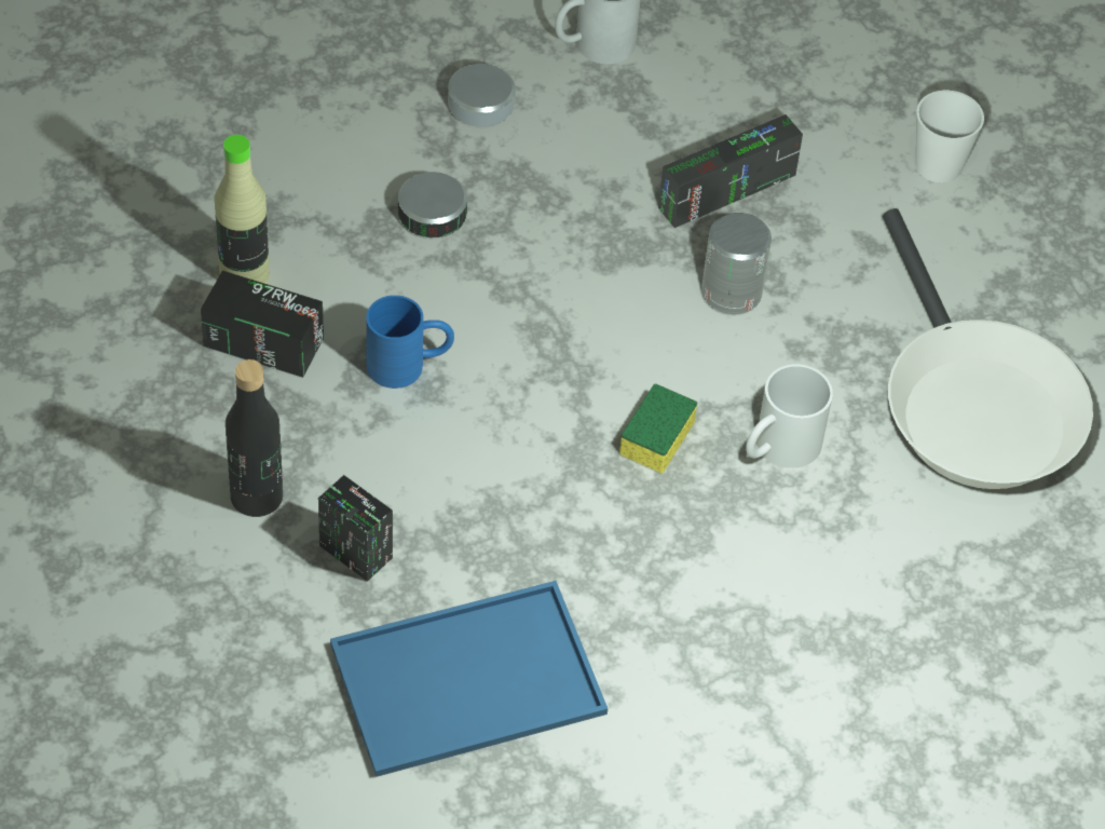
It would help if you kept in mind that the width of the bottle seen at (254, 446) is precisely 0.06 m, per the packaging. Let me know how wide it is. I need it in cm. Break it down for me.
Actual span = 6.0 cm (as stated)
There's nothing to calculate: the width is 6.0 cm.
